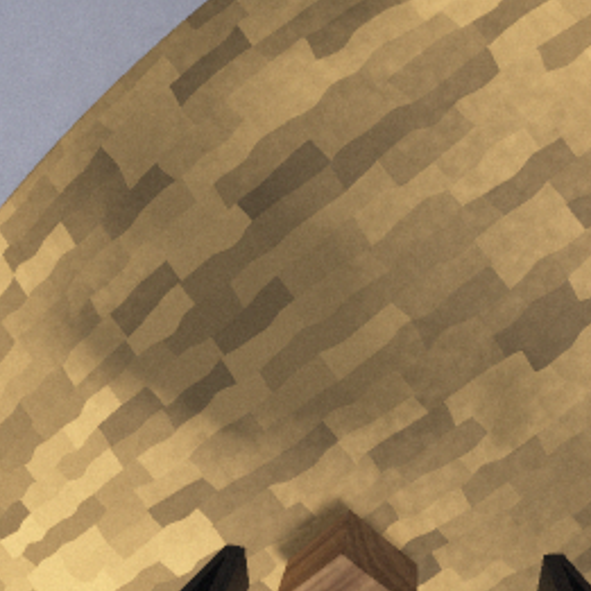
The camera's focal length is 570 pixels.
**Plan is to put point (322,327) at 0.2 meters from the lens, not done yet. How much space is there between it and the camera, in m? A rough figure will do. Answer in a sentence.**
The camera is 0.16 meters from point (322,327).

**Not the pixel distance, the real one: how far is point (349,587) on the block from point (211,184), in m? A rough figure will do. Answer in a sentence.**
My estimate is 0.12 meters.

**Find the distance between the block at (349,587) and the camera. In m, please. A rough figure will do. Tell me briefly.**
About 0.15 meters from the camera.

